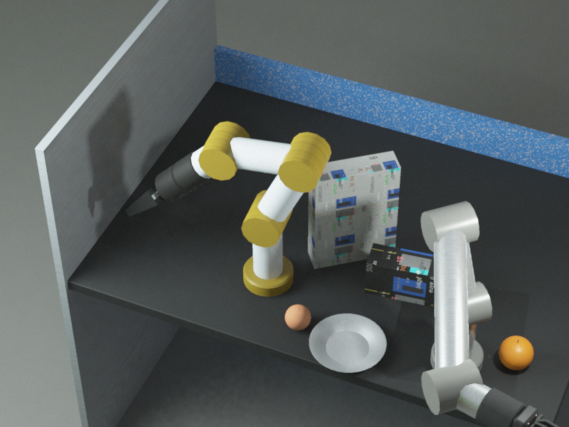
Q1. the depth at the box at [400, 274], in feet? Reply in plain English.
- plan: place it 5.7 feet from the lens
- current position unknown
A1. The distance between the lens and the box at [400, 274] is 10.4 feet.

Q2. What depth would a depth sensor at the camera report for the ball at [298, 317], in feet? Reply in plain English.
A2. Seen from the camera, the ball at [298, 317] lies at a depth of 10.3 feet.

